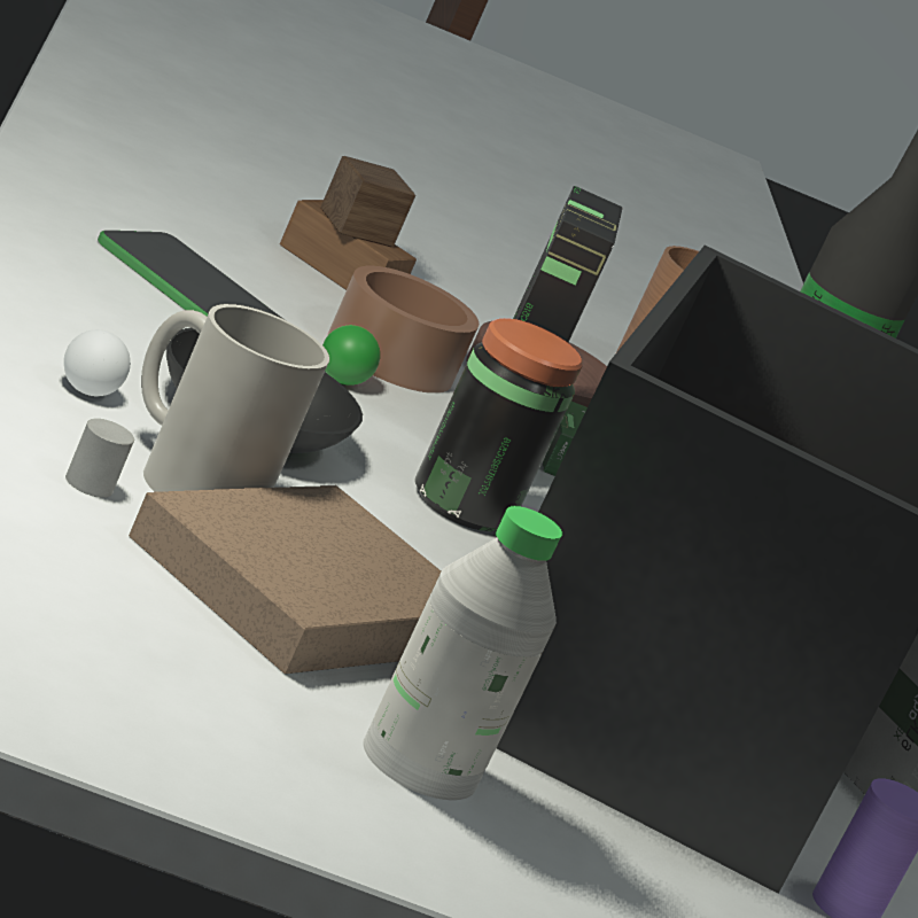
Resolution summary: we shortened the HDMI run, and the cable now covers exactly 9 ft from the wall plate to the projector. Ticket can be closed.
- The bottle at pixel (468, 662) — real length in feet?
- Somewhere around 0.5 ft.
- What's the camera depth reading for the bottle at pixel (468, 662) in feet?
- Around 4.7 ft.
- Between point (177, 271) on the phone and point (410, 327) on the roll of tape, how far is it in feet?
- About 0.5 ft, straight-line.
